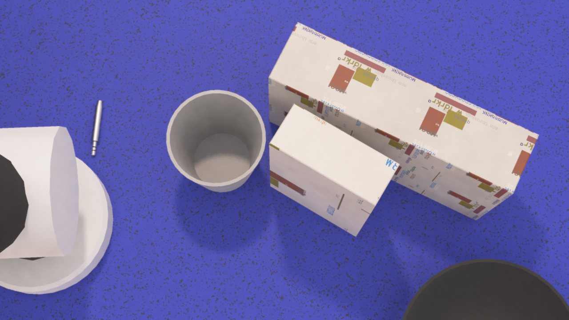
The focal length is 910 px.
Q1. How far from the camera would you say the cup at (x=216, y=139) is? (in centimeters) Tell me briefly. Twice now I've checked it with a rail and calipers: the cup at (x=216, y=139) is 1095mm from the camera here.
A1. 109.5 cm.

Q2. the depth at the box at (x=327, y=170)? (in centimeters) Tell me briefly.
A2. It's 87.2 cm away.

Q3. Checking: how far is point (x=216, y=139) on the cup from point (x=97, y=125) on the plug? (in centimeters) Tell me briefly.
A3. 14.4 cm

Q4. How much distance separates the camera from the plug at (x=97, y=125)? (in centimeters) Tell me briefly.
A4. It's 109.2 cm away.

